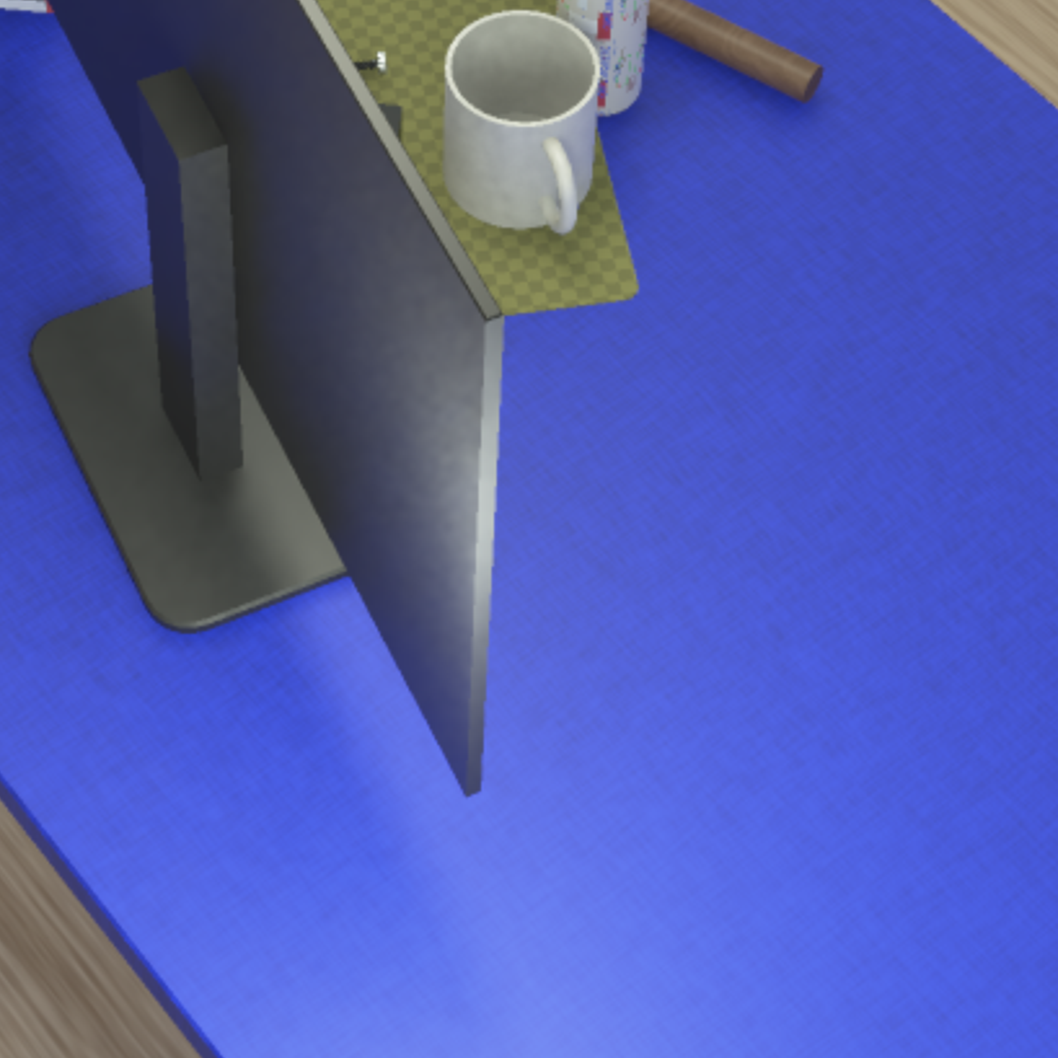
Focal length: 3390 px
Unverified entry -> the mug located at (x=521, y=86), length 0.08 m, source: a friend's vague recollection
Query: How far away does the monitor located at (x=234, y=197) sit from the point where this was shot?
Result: about 1.65 m
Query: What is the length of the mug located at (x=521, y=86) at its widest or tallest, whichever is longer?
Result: about 0.12 m
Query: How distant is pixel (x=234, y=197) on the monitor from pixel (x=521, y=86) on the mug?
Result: about 0.37 m
